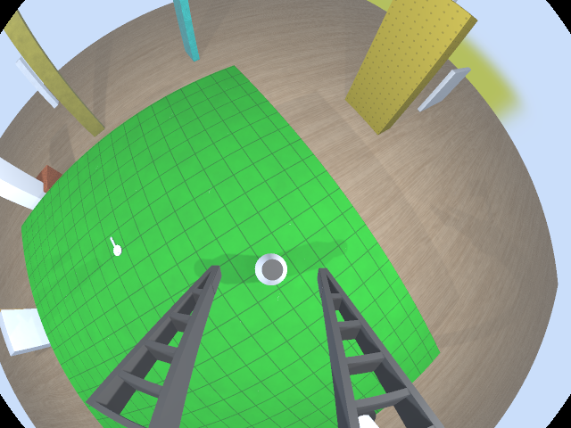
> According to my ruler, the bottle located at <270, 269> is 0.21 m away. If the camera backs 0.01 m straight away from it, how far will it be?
0.22 m
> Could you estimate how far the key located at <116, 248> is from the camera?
0.289 m
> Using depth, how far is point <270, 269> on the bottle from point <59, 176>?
1.085 m
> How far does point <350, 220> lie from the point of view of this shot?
0.352 m
